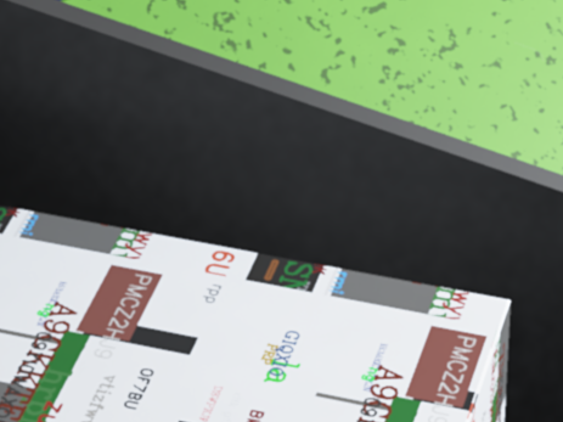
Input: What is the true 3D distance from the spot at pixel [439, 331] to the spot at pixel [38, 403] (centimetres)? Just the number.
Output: 12.1
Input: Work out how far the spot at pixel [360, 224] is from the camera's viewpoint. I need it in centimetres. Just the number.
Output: 75
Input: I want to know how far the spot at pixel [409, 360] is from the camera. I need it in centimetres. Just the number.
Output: 65.3
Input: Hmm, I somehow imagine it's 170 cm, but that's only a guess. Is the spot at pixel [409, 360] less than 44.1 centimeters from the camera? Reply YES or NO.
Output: NO
